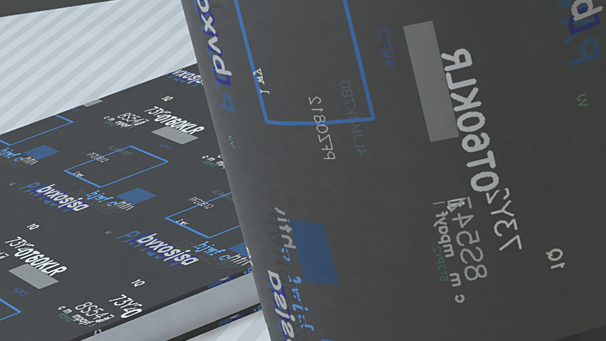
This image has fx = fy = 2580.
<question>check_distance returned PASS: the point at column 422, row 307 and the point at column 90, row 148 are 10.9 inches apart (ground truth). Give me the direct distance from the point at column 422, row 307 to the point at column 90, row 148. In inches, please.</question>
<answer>10.9</answer>
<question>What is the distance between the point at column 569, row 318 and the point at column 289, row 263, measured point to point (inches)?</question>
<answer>1.6</answer>
